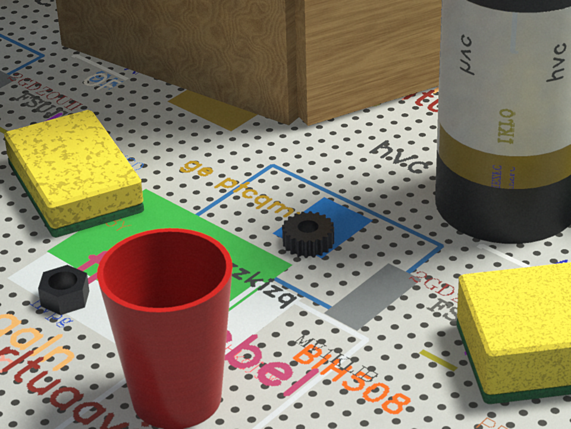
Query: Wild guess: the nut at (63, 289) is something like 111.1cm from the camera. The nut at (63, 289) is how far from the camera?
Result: 87.8cm
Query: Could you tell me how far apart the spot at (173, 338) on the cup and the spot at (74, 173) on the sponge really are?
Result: 22.5cm
